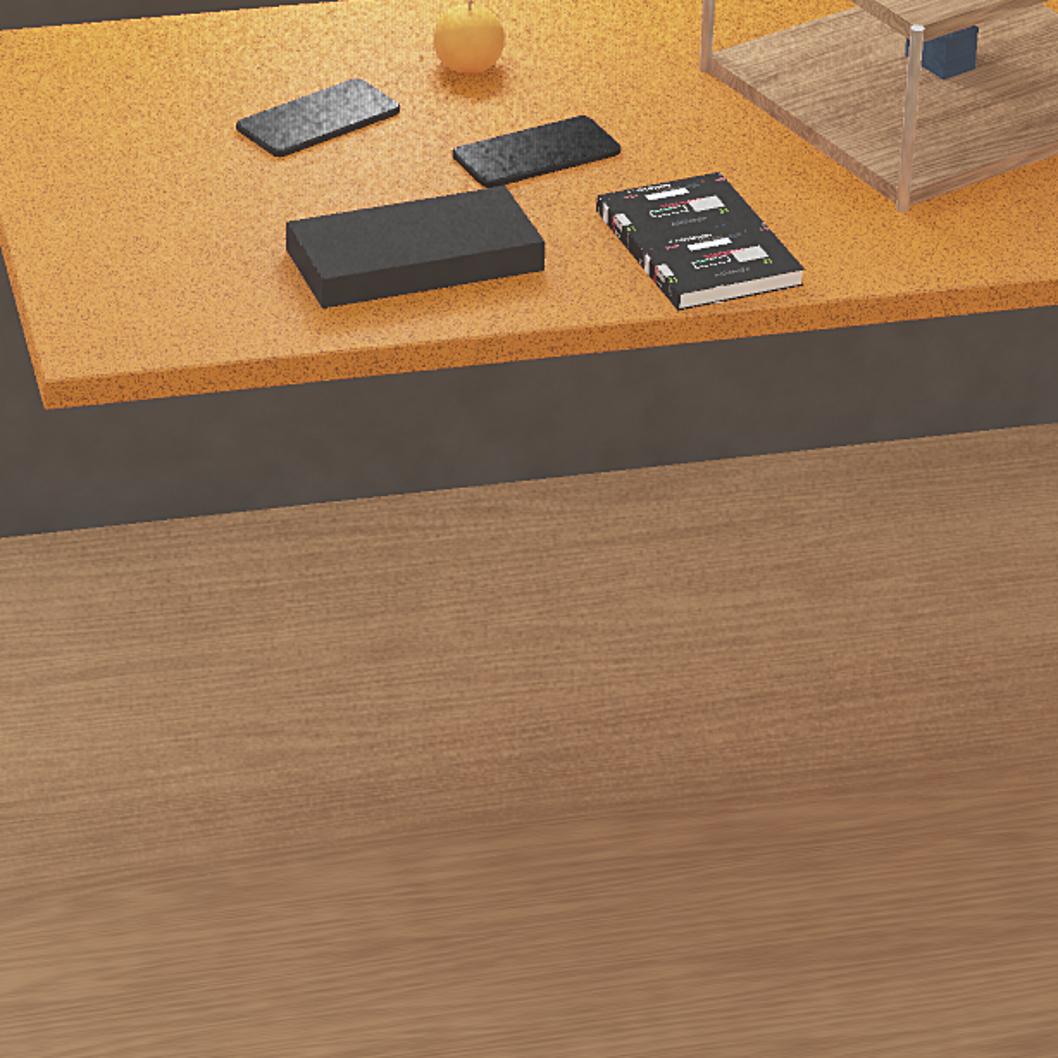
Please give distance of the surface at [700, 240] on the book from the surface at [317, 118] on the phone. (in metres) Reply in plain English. Approximately 0.4 m.
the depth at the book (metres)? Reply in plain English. Somewhere near 4.11 m.
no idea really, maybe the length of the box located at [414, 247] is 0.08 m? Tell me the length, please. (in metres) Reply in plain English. Roughly 0.21 m.
